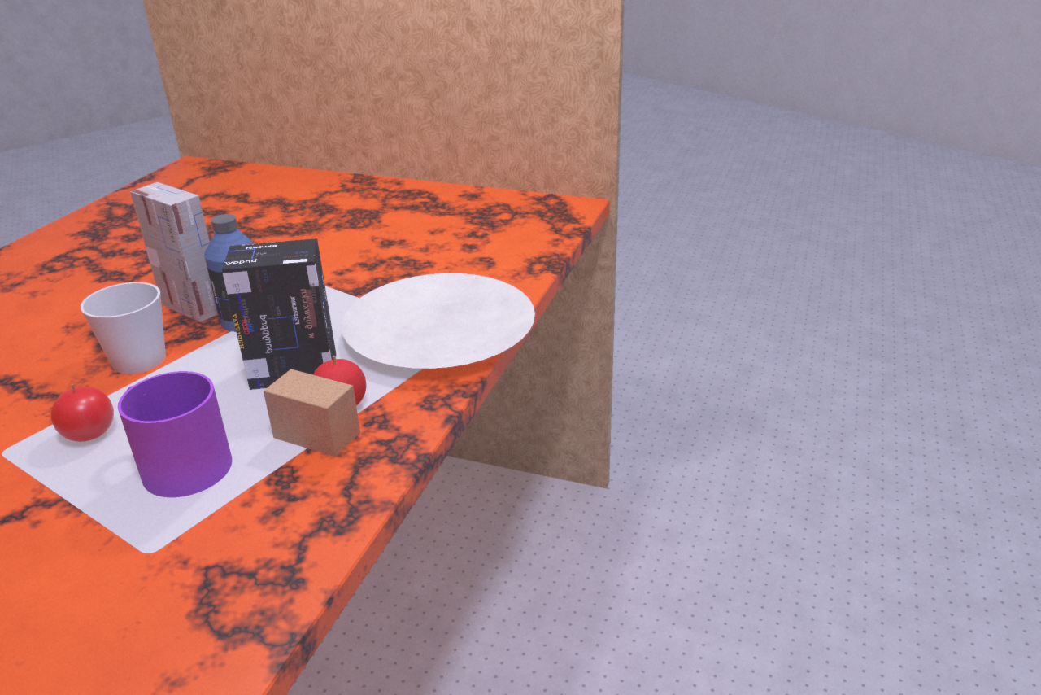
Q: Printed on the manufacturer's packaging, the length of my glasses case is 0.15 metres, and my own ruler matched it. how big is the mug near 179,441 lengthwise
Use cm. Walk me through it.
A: Depth ≈ 87.3 cm
Edges: (158, 375), (197, 492)
Size in pixels = √((197 - 158)² + (492 - 375)²) = 123 px
Focal length ≈ 870 px
True size = depth · size in pixels / focal length = 87.3 · 123 / 870 = 12.3 cm
